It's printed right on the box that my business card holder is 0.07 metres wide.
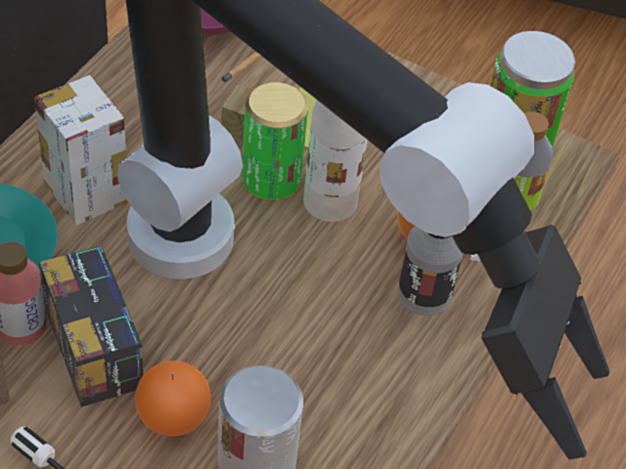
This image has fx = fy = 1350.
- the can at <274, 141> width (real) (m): 0.06
